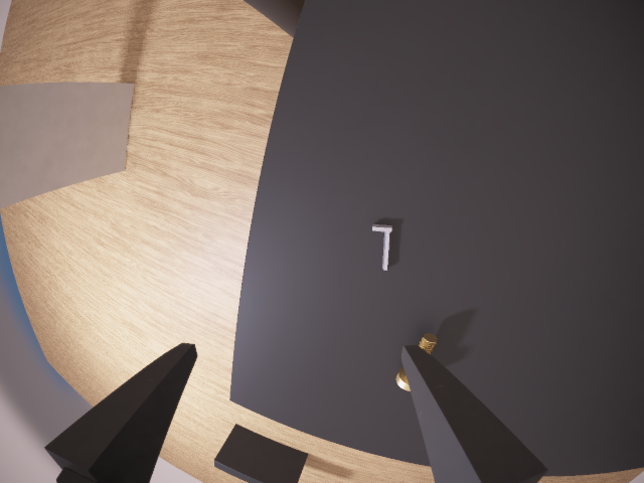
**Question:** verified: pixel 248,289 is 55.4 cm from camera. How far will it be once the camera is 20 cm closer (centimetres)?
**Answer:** That comes to 35.4 cm.

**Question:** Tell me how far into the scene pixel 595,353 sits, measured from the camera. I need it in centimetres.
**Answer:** The camera is 40.7 cm from pixel 595,353.

